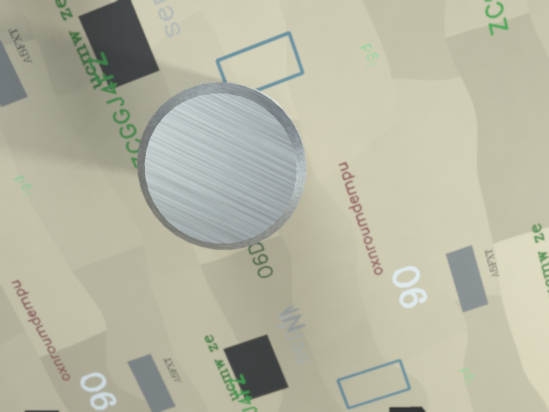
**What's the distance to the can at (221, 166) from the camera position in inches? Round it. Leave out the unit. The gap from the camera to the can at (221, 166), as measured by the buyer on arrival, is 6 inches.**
6

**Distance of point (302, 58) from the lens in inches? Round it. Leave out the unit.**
10

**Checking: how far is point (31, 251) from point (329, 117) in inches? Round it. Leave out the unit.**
7

